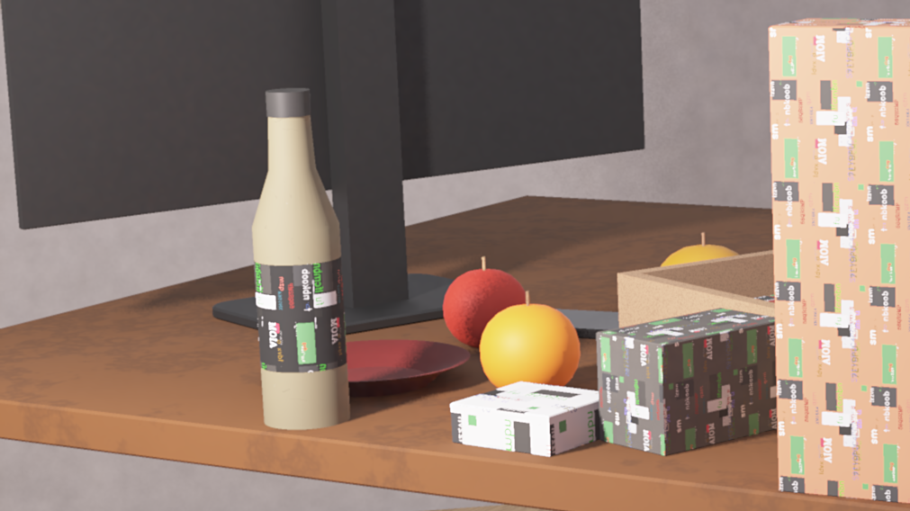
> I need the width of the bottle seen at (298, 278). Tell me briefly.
Something like 0.06 metres.
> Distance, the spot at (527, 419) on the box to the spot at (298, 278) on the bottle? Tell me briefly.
Straight line: 0.2 metres.
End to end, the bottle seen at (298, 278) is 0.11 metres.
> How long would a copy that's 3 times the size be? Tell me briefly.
That comes to 0.33 metres.
